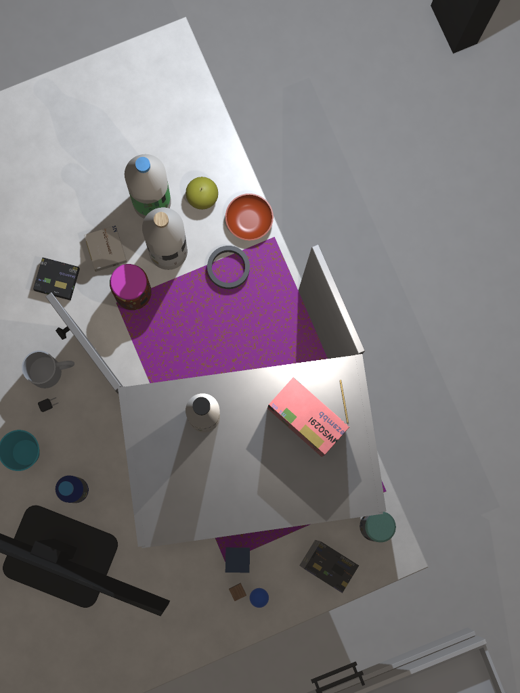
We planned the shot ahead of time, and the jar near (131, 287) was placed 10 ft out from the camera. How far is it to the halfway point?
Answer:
5 ft
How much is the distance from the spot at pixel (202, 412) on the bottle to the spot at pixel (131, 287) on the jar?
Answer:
roughly 2.5 ft
